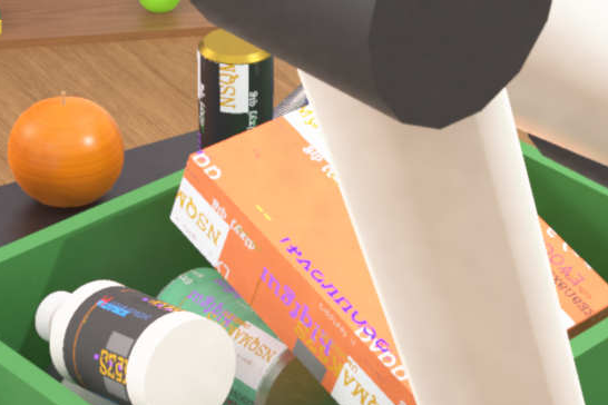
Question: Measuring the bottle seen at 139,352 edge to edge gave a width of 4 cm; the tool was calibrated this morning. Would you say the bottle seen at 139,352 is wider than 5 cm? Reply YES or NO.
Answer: NO

